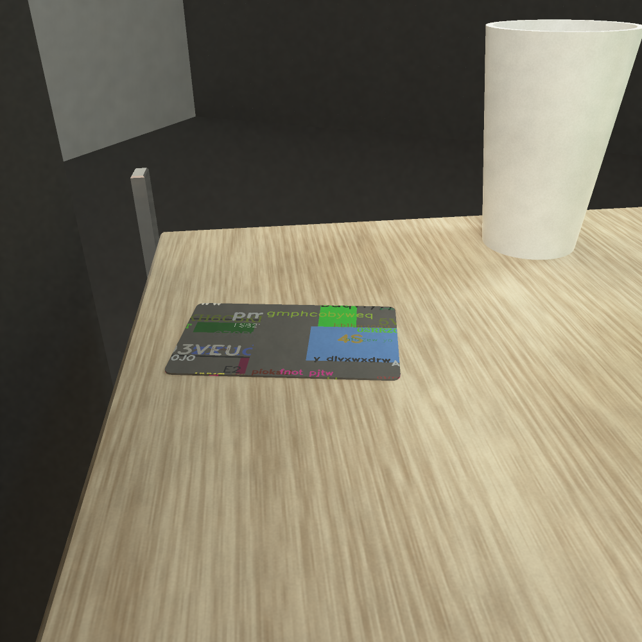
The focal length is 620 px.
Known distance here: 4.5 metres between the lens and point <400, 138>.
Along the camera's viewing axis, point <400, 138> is 4.5 metres out.
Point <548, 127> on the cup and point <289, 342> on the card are 0.186 metres apart.
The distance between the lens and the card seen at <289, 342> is 0.302 metres.
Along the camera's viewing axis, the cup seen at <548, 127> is 0.339 metres out.
